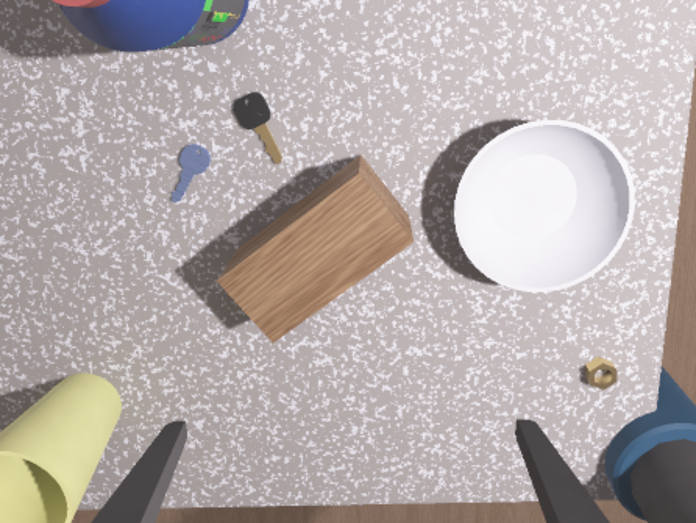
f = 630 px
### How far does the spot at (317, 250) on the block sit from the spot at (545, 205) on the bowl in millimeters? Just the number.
159

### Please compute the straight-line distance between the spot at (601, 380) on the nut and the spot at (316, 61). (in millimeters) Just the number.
305

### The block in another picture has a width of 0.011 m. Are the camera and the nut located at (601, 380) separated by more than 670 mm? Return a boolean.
false

